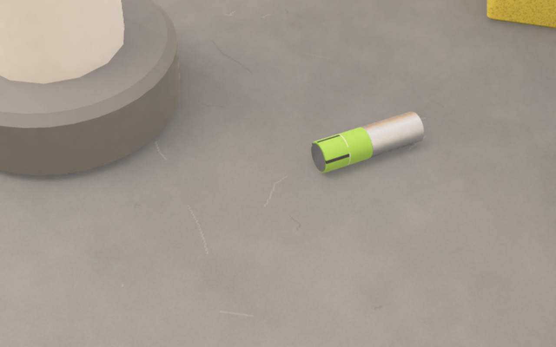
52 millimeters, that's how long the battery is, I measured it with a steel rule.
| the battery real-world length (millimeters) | 52 |
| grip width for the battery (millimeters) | 14 |
